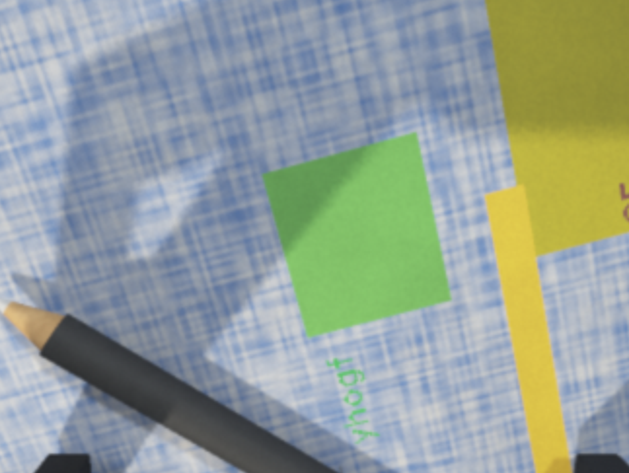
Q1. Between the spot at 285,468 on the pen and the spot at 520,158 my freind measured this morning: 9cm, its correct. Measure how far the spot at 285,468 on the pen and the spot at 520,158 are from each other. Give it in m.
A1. 0.09m

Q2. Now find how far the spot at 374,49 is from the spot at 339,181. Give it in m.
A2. Roughly 0.029m

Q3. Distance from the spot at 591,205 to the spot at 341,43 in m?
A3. Roughly 0.068m

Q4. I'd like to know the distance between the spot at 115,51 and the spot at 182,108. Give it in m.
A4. Roughly 0.018m

